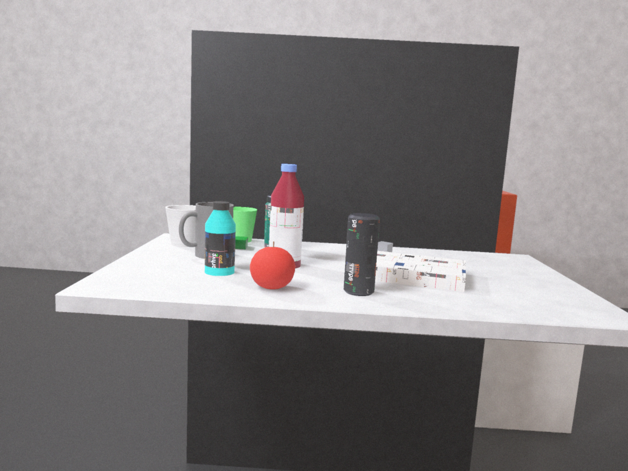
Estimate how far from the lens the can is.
87.1 cm
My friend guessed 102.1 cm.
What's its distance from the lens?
87.1 cm
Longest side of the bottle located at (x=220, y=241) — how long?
13.5 cm
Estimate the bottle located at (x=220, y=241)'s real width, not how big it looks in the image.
5.3 cm
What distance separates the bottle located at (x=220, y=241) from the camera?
95.3 cm
